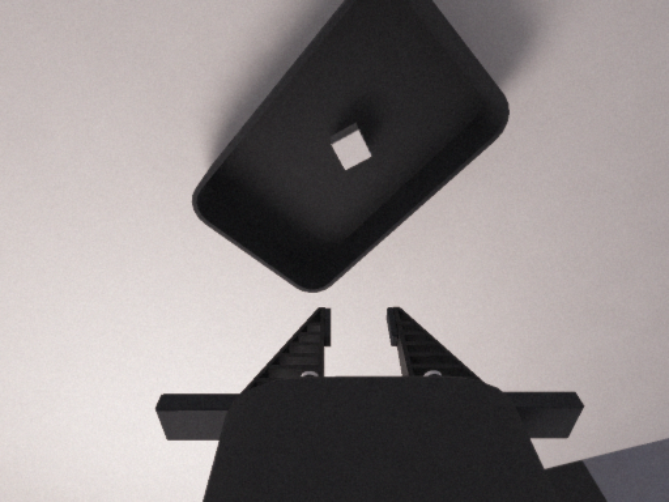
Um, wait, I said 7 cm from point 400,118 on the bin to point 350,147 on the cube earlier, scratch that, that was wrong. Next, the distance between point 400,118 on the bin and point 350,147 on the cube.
About 5.4 cm.

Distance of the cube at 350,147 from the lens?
About 31.9 cm.

